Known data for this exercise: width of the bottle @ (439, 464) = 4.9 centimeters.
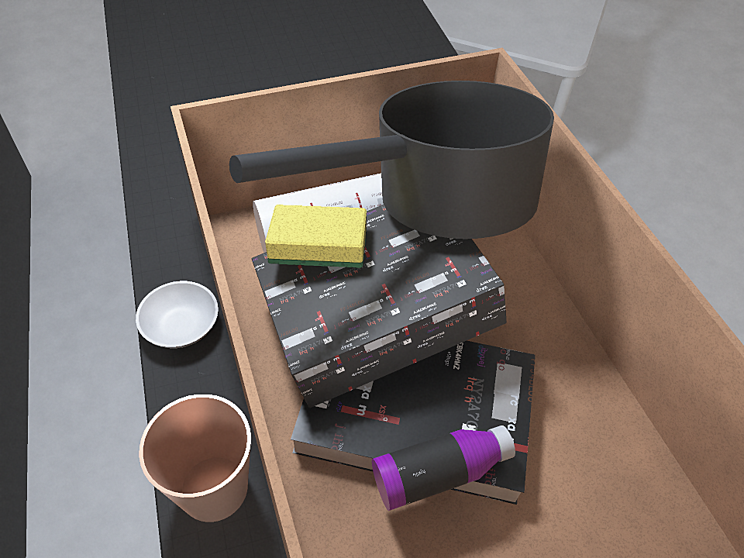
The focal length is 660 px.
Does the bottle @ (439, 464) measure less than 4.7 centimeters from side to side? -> no
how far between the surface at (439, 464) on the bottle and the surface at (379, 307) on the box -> 17.1 centimeters
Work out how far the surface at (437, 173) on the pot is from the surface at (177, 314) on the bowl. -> 37.9 centimeters
